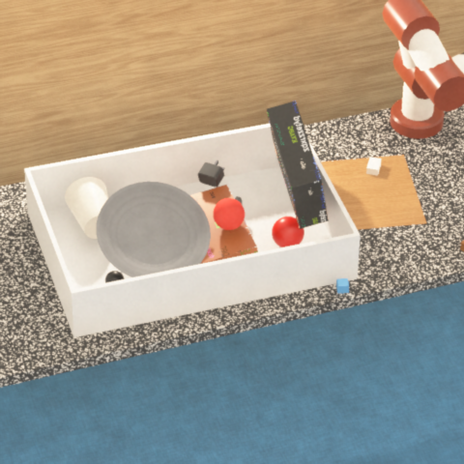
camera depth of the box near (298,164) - 4.2 m
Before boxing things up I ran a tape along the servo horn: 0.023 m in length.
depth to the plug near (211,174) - 4.4 m
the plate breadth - 0.2 m
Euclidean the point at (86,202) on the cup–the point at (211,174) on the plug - 0.3 m
